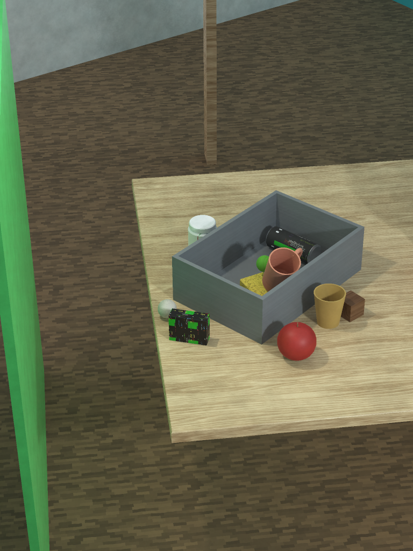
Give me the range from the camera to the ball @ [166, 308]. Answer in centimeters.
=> 271 centimetres.
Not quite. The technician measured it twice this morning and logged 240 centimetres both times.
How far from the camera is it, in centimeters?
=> 240 centimetres.
